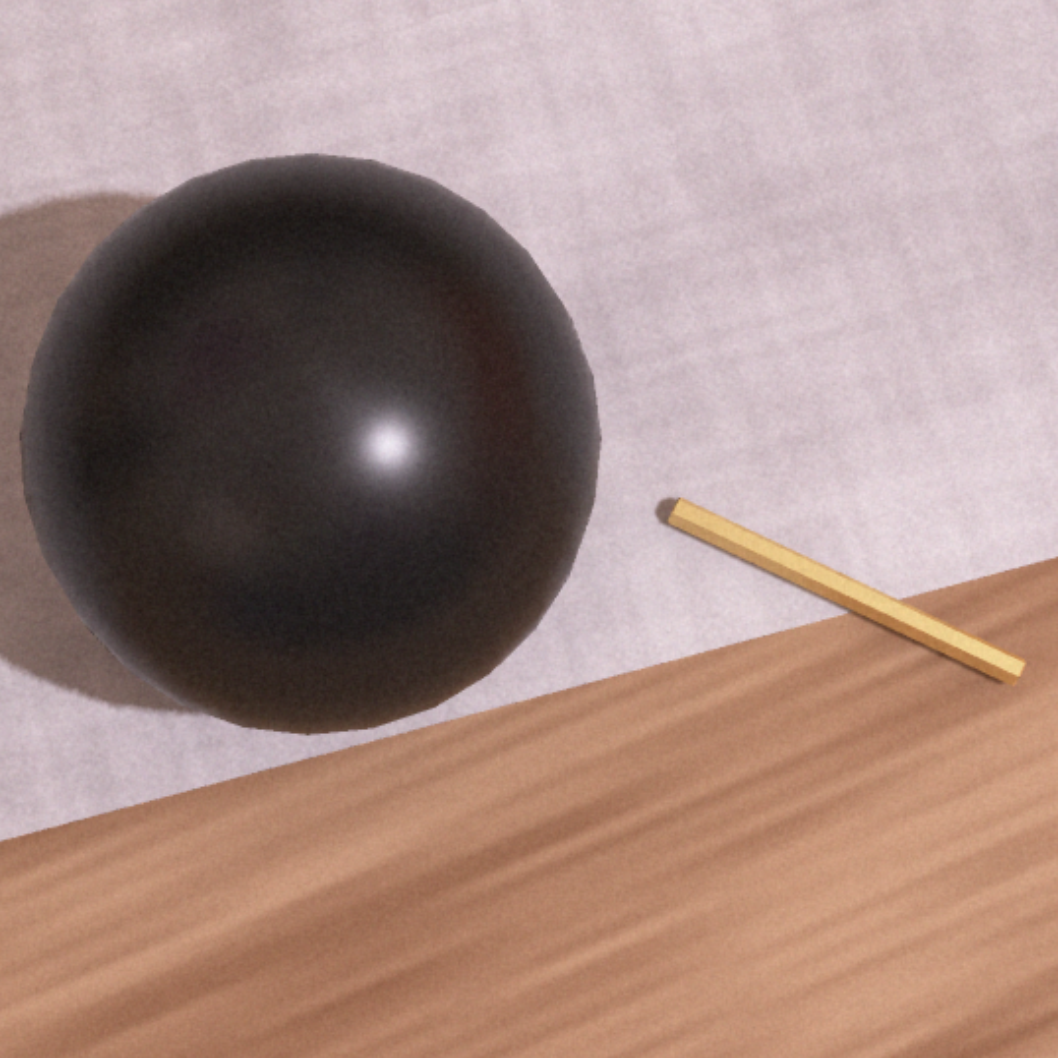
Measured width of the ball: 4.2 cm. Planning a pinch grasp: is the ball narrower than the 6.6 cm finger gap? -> yes
